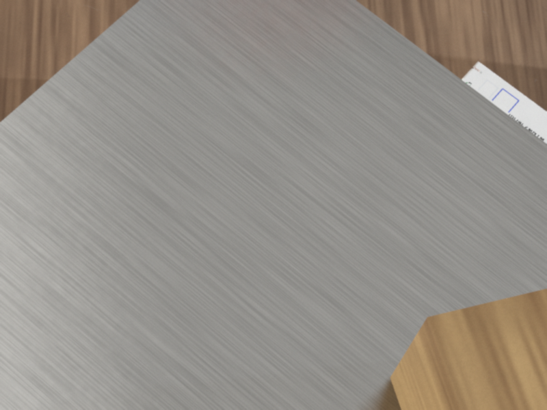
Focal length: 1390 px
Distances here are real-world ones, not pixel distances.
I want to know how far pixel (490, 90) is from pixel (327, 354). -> 25.7 centimeters.
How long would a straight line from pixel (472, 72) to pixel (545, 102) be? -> 15.9 centimeters.
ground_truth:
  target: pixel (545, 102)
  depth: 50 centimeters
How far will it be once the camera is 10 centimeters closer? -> 40 centimeters.
